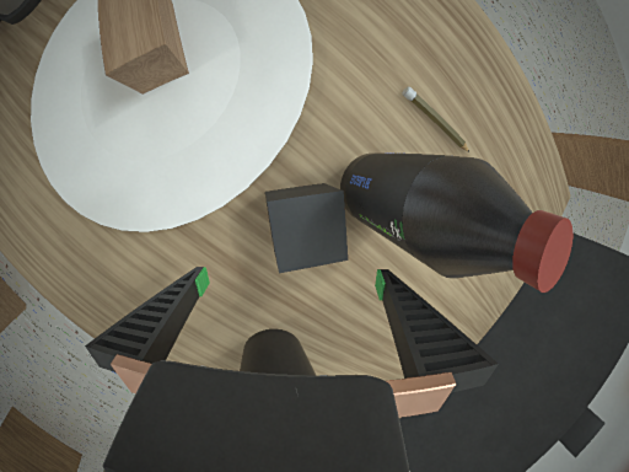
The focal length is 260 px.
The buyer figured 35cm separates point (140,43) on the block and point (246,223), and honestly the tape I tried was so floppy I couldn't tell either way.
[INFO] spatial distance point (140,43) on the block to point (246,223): 16.1cm.
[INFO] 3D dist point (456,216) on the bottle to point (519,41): 170.4cm.
